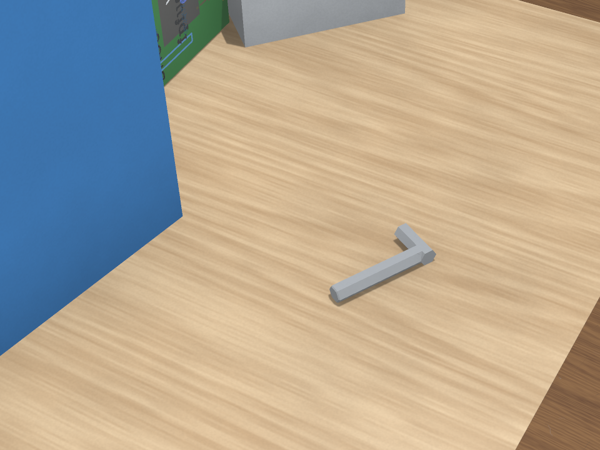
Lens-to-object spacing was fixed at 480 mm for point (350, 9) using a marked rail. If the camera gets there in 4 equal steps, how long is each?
120 mm

